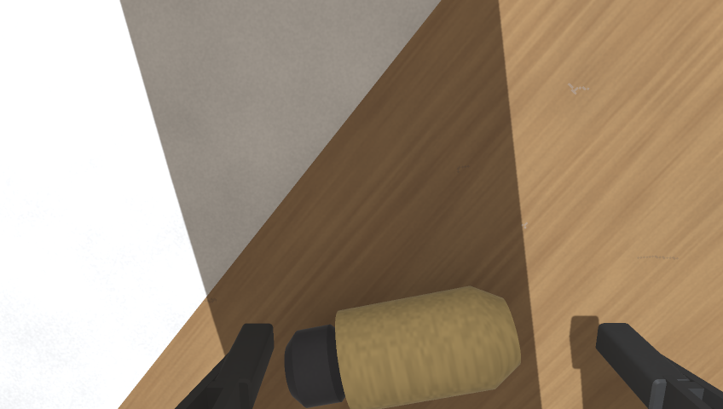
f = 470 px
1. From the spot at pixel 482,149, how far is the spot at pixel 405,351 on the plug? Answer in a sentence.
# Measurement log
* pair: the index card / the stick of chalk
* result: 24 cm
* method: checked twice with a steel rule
My estimate is 5.1 cm.
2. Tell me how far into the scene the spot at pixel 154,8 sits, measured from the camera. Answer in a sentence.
It's roughly 10.9 cm from the lens.
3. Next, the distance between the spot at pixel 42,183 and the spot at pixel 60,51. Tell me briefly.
Roughly 3.4 cm.
